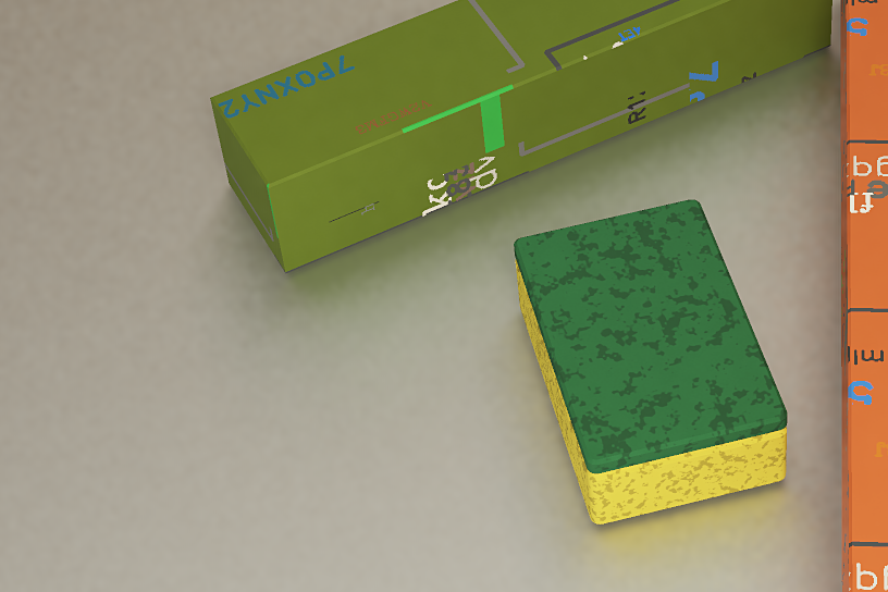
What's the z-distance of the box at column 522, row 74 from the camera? Approx. 75.5 cm.
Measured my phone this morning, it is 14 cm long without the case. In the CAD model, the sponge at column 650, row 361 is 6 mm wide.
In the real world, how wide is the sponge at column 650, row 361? I think there's been a mix-up: it looks like 6 cm, not 6 mm.
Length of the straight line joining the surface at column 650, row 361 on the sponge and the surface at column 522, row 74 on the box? Approx. 11.5 cm.
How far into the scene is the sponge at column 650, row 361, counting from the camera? Approx. 68.8 cm.
